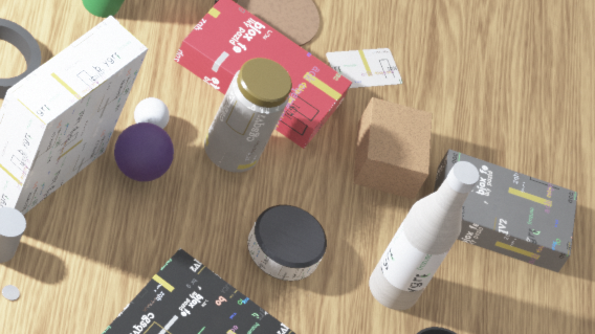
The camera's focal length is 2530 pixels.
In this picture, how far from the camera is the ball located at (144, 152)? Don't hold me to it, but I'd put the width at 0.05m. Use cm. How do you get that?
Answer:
Actual span ≈ 6.5 cm
Opposite edges: (123, 131), (164, 172)
Span in the image = √((164 - 123)² + (172 - 131)²) = 58 px
Depth = focal length · actual span / span in the image = 2530 · 6.5 / 58 = 283.5 cm
